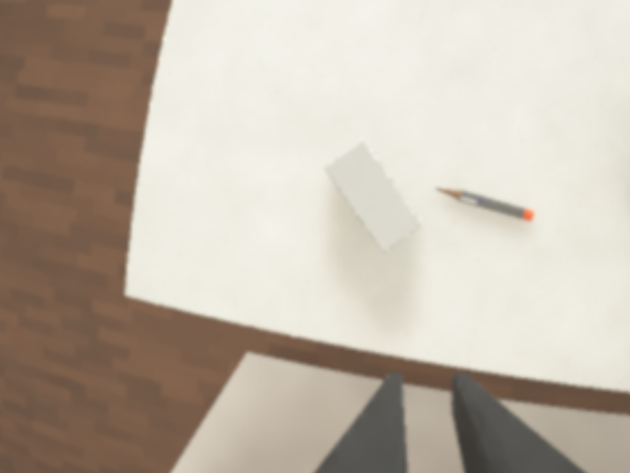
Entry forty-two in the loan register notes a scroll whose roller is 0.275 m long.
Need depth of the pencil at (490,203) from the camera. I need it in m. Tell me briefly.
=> Roughly 0.44 m from the viewpoint.
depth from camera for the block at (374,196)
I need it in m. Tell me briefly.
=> Roughly 0.411 m.
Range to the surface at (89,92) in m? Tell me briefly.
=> Approximately 1.257 m.
